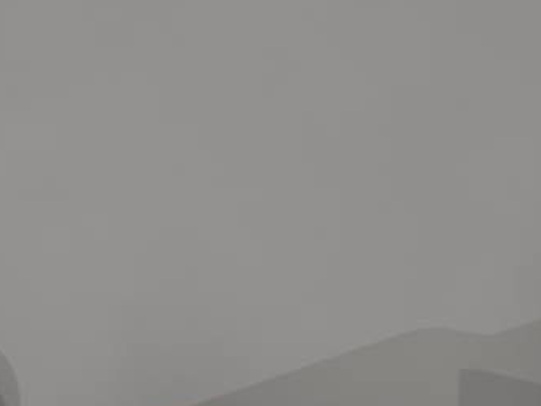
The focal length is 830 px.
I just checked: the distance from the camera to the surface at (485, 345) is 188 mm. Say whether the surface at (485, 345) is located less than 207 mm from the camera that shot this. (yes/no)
yes
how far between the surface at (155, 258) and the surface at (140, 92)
39 mm
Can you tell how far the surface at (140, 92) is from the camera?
199 mm
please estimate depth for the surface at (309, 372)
196 mm
